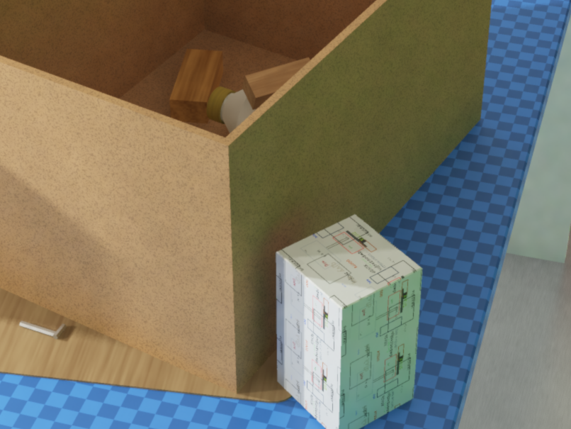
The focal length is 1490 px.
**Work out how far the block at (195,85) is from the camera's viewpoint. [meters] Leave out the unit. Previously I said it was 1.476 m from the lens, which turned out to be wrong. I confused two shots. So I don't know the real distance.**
1.334

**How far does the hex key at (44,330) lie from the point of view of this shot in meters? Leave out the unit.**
1.118

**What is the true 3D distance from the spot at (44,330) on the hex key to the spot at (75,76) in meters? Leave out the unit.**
0.266

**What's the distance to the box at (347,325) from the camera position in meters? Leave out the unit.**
0.971

